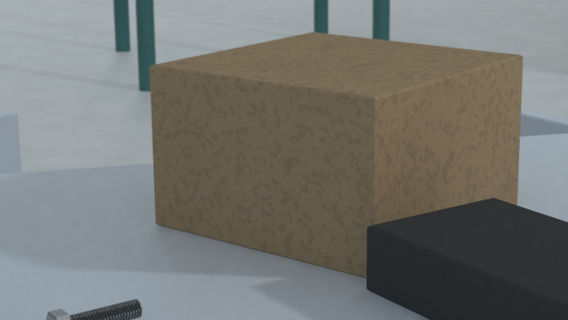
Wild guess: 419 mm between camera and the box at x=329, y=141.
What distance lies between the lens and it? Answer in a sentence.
The range from the camera to the box at x=329, y=141 is 408 mm.

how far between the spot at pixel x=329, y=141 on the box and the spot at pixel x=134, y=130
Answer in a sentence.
A string stretched from the spot at pixel x=329, y=141 on the box to the spot at pixel x=134, y=130 would measure 1256 mm.

